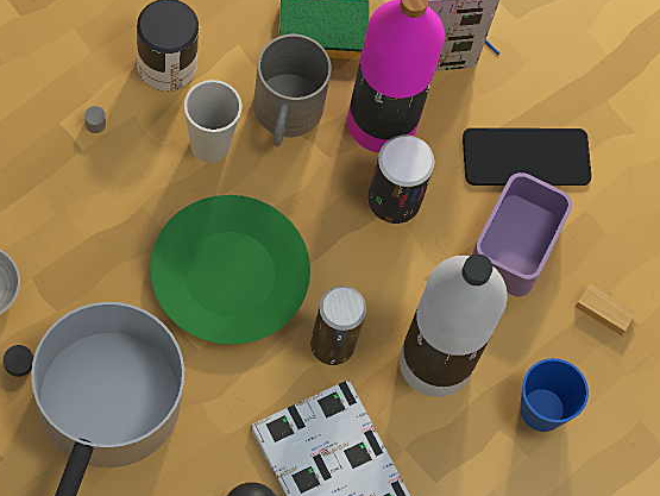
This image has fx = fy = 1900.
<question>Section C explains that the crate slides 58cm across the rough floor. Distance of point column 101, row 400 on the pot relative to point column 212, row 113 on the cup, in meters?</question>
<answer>About 0.38 meters apart.</answer>
